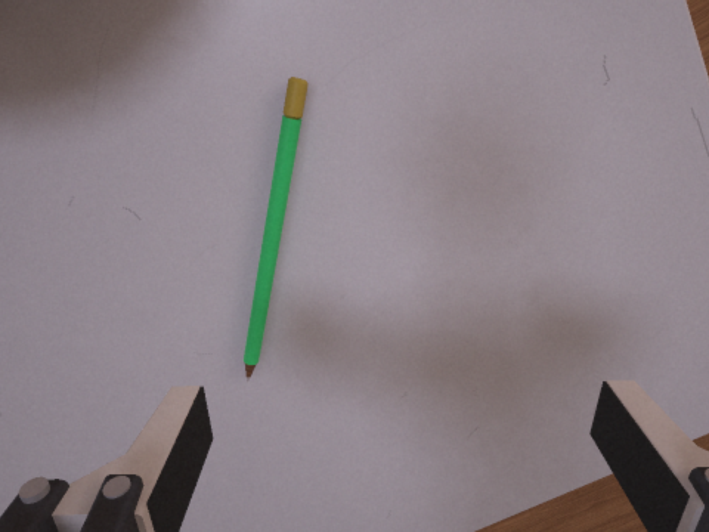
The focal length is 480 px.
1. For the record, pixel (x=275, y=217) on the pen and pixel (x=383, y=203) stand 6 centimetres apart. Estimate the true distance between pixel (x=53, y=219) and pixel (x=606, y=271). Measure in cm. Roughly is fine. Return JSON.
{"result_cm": 32}
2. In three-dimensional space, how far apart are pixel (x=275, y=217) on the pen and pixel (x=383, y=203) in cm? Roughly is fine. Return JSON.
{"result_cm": 6}
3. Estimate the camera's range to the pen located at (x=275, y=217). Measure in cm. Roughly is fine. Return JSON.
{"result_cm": 26}
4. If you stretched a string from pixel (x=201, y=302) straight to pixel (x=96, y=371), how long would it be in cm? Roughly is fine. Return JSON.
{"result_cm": 9}
